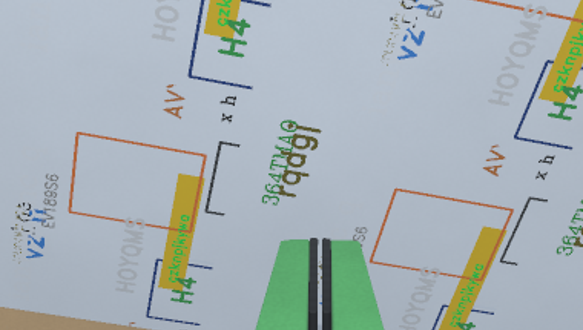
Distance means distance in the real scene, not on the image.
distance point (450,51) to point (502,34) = 0.5 inches
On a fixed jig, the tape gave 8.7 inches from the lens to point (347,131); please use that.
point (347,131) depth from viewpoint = 8.7 inches
